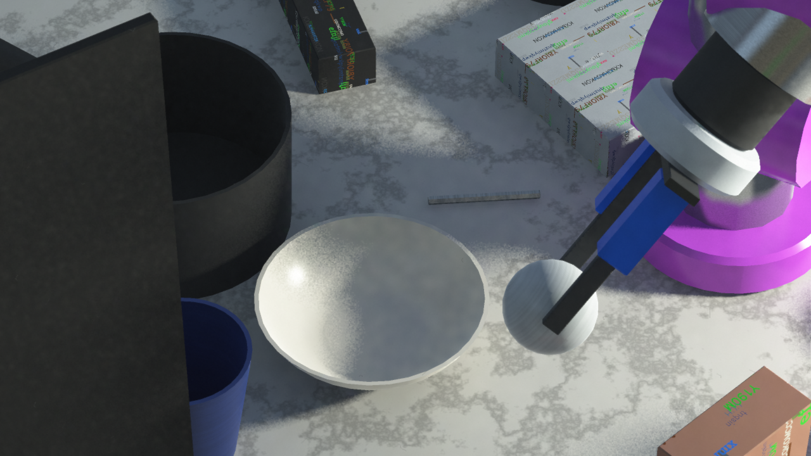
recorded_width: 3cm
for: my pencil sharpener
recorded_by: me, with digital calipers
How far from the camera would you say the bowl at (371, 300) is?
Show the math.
Actual size ≈ 15.4 cm
Endpoints: (254, 306), (488, 296)
Size in pixels = √((488 − 254)² + (306 − 296)²) = 234 px
Focal length ≈ 2760 px
Distance = focal length × actual size / size in pixels = 2760 × 15.4 / 234 = 181.6 cm
